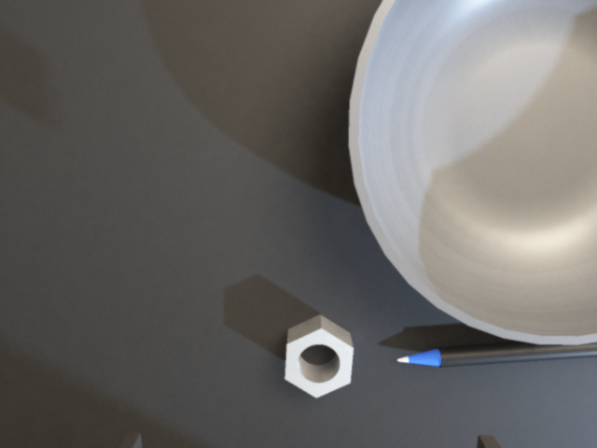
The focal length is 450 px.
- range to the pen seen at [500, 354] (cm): 18
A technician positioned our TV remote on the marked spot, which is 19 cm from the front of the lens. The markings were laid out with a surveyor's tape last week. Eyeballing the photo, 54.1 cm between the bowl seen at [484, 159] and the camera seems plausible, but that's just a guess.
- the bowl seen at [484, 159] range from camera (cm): 16.8
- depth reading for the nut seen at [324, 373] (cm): 18.3
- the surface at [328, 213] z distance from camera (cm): 17.7
